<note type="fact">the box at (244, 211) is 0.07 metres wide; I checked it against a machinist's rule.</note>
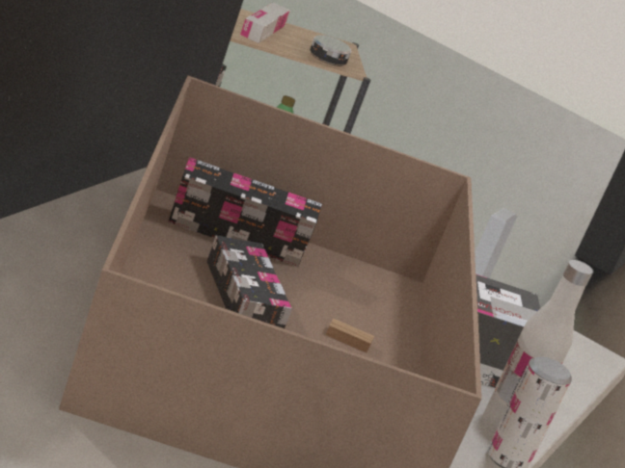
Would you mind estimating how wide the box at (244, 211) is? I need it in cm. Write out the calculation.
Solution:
Physical size ≈ 7.0 cm (as stated)
So the width is 7.0 cm.
